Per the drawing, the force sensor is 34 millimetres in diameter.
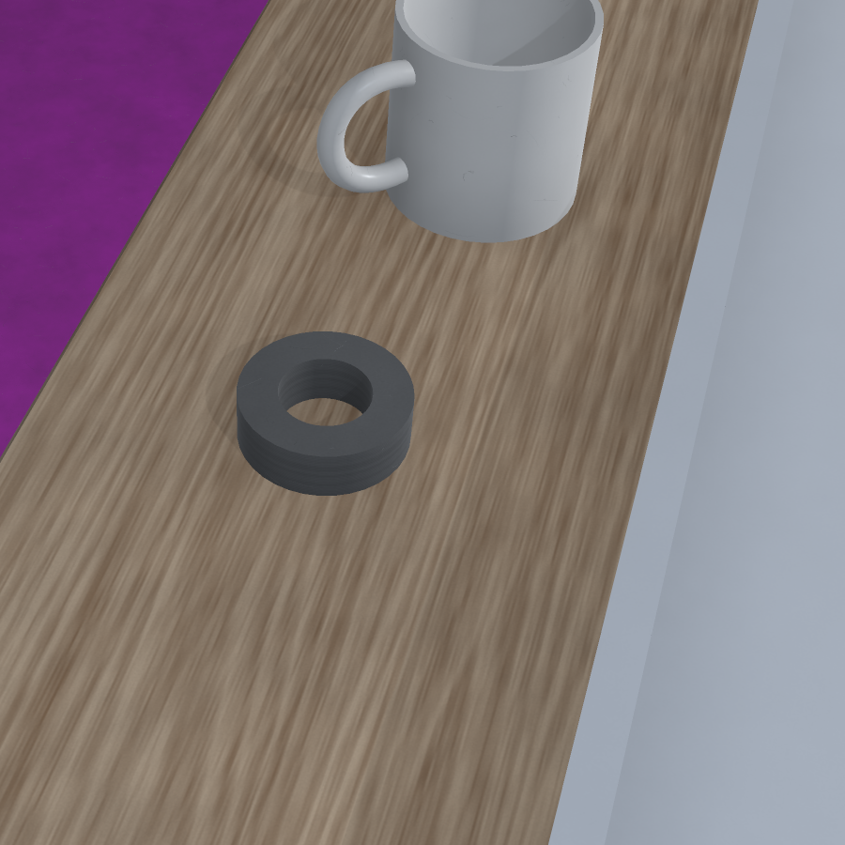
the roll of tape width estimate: 58 millimetres.
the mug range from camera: 645 millimetres.
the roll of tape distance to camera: 583 millimetres.
